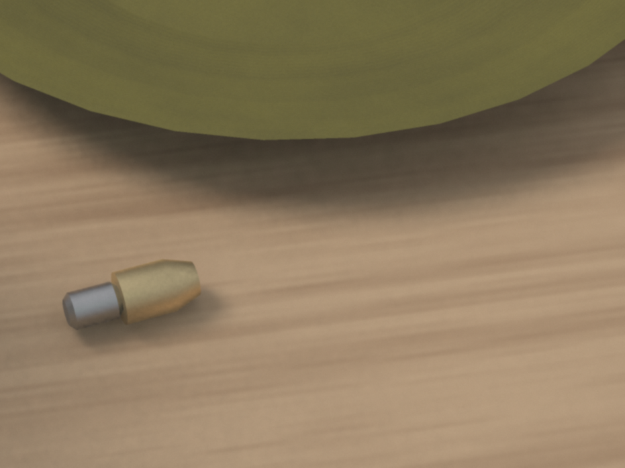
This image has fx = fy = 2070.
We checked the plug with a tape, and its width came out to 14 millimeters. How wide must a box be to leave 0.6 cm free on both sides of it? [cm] That would be 2.6 cm.
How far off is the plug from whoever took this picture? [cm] The depth is 53 cm.
